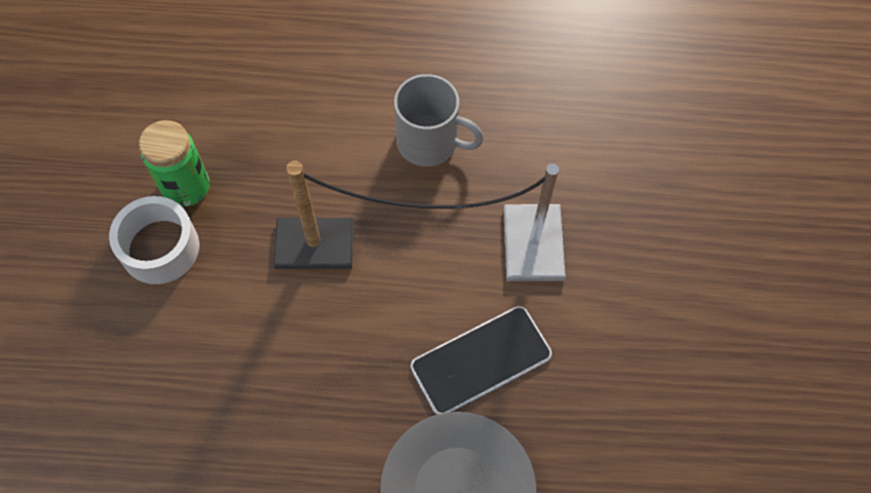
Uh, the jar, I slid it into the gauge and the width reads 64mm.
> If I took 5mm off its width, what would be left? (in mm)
59mm.
